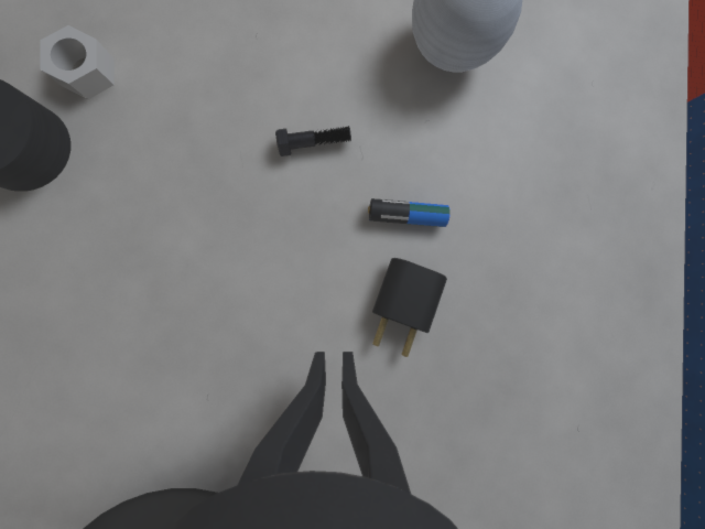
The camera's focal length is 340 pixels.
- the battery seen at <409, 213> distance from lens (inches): 8
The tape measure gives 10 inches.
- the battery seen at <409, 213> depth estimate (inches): 10
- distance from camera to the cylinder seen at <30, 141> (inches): 9
